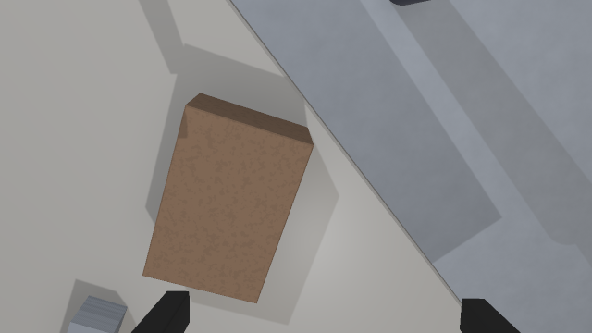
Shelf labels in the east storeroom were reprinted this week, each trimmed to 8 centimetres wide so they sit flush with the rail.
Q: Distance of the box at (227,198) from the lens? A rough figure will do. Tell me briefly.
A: 24 centimetres or so.
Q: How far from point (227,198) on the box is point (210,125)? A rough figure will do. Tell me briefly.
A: Approximately 5 centimetres.
